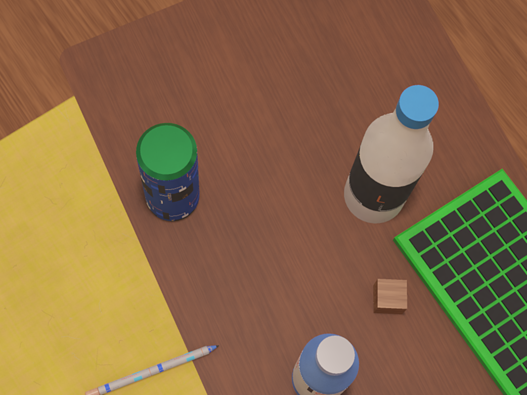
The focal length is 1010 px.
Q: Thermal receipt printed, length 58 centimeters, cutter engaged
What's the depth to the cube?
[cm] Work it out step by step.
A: True size ≈ 3.1 cm
Edges: (373, 296), (406, 296)
Size in the image = 406 − 373 = 33 px
Depth = focal length × true size ÷ size in the image = 1010 × 3.1 ÷ 33 = 94.9 cm
